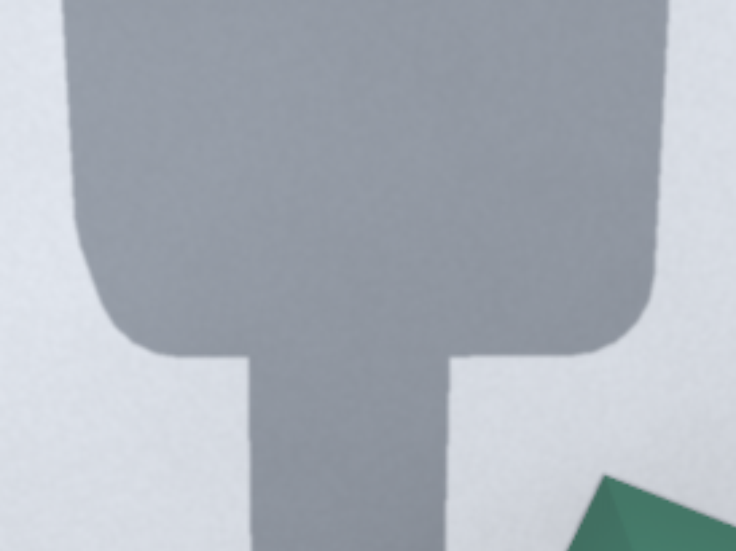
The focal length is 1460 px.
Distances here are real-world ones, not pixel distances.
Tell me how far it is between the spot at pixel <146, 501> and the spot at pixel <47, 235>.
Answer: 0.8 in
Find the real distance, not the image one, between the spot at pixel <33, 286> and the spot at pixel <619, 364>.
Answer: Around 1.7 in, point to point.
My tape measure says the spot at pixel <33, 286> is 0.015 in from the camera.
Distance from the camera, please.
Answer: Roughly 4.3 in. The 0.015 in figure must have the wrong number or unit.
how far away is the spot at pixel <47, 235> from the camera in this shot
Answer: Depth: 4.2 in.
